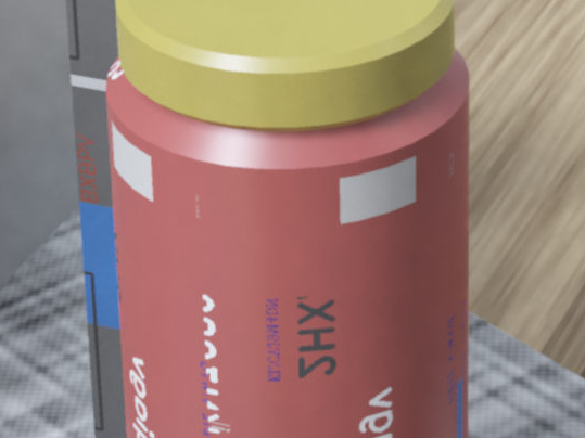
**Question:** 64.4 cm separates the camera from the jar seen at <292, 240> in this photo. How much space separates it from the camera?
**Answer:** 64.4 cm from the camera.

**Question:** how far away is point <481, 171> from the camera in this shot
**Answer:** The depth is 90.1 cm.

